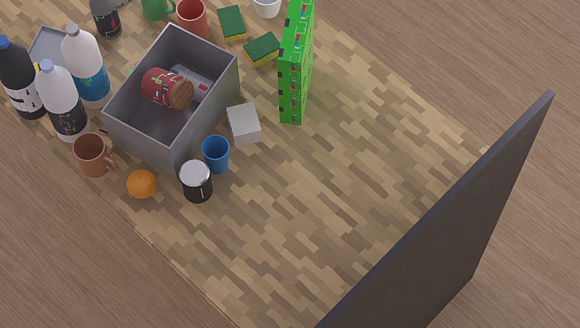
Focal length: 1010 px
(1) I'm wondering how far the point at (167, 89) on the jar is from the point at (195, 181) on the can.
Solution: 0.8 feet
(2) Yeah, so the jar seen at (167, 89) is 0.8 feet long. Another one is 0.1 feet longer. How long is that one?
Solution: 0.9 feet
